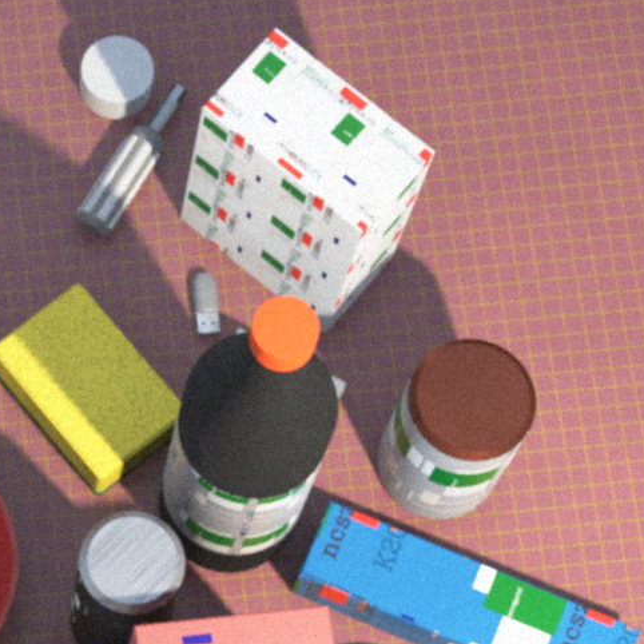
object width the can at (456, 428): 0.06m
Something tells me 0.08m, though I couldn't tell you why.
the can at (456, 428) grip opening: 0.06m
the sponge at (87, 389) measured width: 0.07m
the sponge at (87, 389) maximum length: 0.1m
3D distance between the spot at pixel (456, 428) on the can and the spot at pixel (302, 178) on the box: 0.15m
